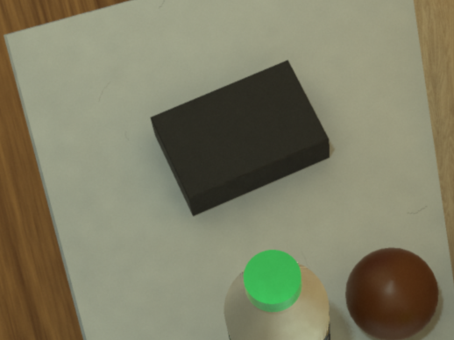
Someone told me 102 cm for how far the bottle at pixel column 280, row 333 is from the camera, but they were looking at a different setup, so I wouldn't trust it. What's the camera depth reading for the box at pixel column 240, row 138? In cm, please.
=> 98.2 cm.
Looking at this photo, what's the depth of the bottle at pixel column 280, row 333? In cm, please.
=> 82.4 cm.
